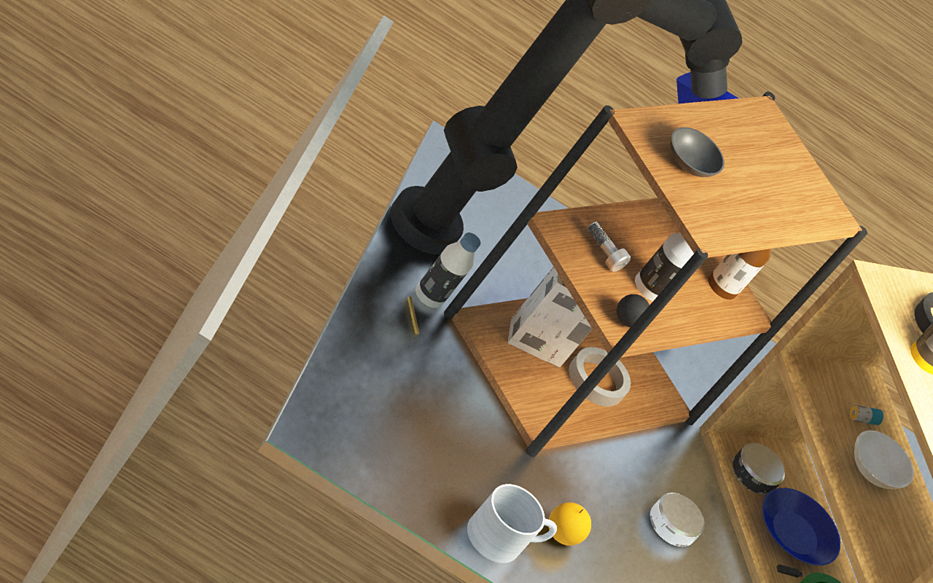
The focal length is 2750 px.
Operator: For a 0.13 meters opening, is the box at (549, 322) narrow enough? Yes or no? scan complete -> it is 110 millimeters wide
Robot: yes
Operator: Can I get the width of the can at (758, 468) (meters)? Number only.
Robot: 0.08
